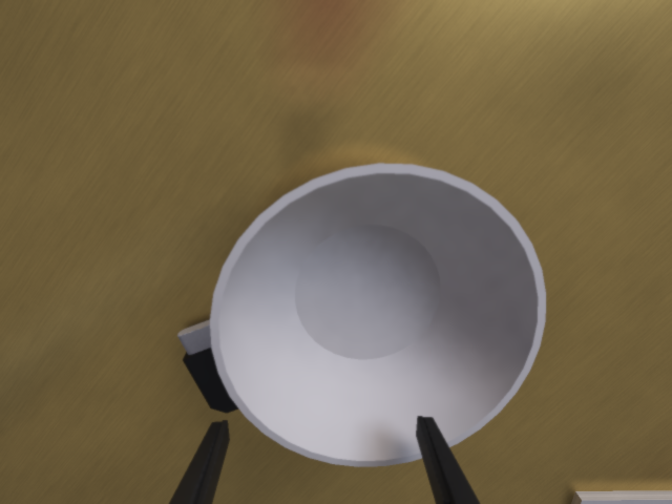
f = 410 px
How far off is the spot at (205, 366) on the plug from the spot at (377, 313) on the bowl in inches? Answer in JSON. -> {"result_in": 3.1}
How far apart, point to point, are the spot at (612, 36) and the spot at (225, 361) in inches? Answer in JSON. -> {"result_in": 7.5}
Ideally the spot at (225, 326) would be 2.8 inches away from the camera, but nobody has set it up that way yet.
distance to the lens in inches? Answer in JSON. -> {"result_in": 5.7}
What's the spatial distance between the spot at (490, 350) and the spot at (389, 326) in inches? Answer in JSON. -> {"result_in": 1.7}
